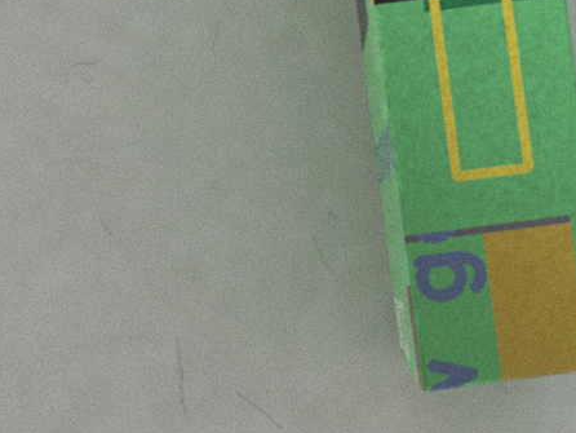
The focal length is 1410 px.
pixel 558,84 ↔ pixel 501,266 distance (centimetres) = 3.6
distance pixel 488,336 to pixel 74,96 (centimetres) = 13.7
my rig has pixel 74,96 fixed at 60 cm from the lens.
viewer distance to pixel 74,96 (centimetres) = 60
